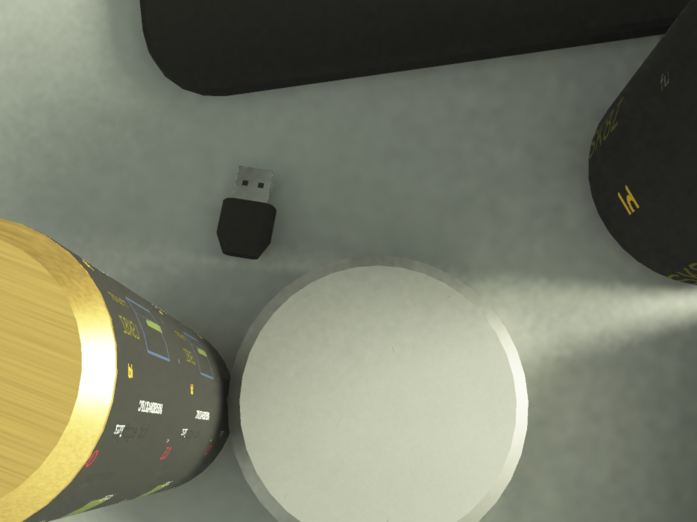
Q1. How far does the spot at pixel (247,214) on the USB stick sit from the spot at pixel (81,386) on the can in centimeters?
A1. roughly 13.9 cm

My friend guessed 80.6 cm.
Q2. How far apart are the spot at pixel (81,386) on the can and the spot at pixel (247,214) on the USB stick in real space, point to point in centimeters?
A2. roughly 13.9 cm

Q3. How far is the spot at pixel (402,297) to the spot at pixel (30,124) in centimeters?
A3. roughly 14.8 cm

